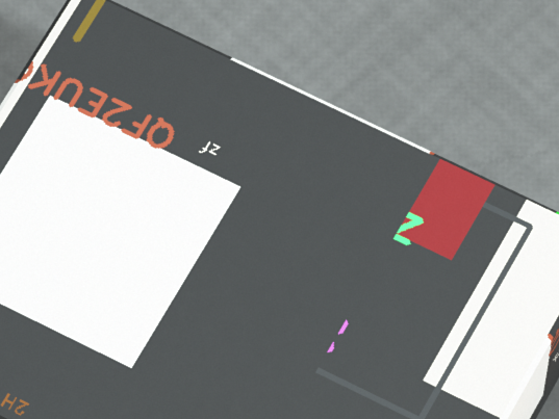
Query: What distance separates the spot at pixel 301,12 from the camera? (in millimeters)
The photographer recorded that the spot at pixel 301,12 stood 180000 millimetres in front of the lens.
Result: Roughly 785 millimetres. The 180000 millimetres figure must have the wrong number or unit.
